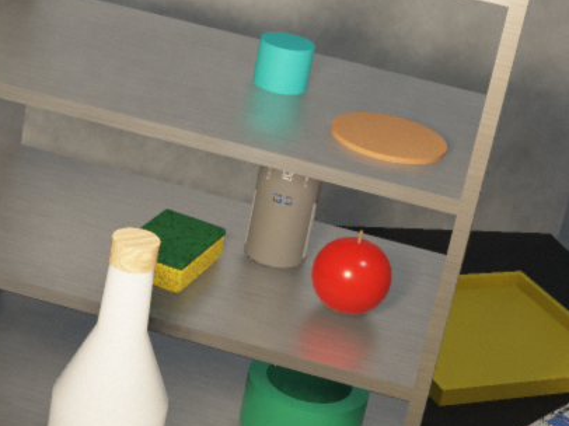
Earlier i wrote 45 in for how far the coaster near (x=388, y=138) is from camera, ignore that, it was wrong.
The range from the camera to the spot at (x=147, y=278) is 37 in.
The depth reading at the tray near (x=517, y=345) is 61.6 in.
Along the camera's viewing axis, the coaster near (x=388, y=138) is 44.3 in out.
